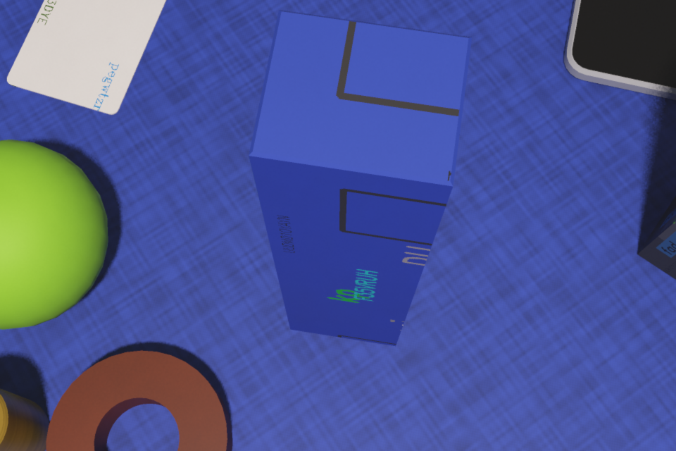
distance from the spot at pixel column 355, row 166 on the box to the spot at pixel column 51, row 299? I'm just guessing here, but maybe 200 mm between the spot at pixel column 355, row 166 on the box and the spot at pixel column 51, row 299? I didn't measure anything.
180 mm
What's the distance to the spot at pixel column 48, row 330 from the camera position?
363 mm
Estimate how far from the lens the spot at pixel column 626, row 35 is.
398 mm
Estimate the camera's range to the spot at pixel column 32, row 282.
314 mm
